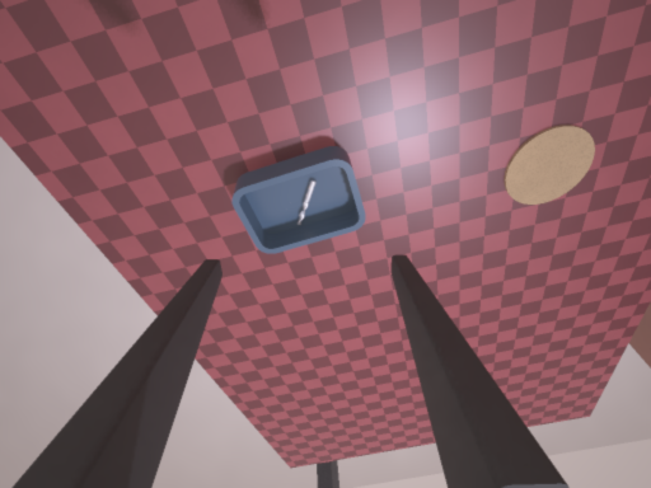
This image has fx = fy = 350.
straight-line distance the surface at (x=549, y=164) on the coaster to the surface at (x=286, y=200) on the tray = 11.7 in
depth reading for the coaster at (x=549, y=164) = 15.4 in
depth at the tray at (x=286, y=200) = 15.6 in
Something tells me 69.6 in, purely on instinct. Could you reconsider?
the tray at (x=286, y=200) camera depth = 15.6 in
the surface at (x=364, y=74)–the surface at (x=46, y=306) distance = 83.3 in
